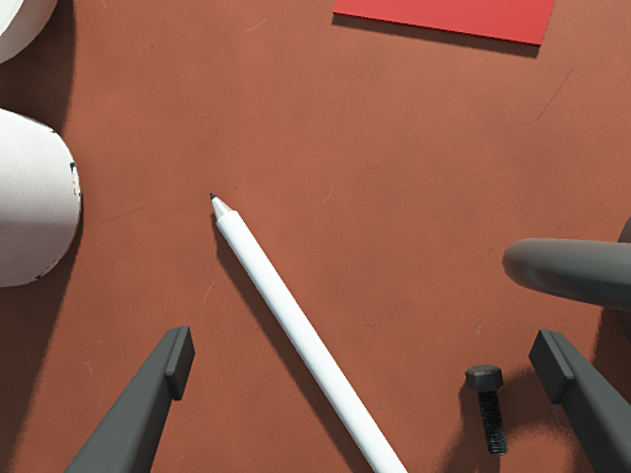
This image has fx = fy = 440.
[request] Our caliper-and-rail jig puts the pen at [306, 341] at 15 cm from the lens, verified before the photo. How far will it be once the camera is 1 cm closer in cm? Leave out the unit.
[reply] 14
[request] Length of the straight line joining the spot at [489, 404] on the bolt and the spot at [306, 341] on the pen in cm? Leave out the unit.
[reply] 6.1
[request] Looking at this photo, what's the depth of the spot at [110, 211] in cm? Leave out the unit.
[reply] 18.4
